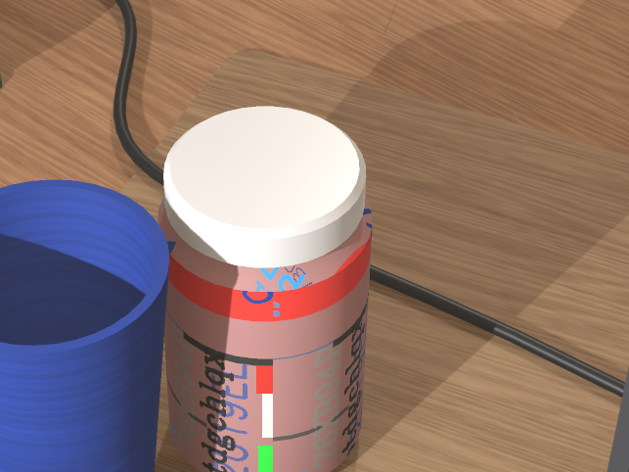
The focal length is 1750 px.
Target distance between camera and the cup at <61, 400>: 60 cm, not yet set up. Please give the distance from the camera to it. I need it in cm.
47 cm
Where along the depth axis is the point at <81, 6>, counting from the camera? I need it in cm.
76 cm
